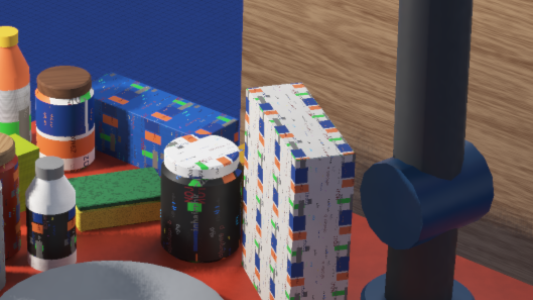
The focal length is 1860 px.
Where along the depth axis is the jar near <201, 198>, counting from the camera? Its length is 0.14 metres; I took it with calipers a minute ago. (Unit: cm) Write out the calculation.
True size = 14.0 cm (from the question)
Edge pixels: (200, 263), (202, 134)
Apparent size = √((202 − 200)² + (263 − 134)²) = 129 px
Depth = focal length × true size / apparent size = 1860 × 14.0 / 129 = 201.9 cm
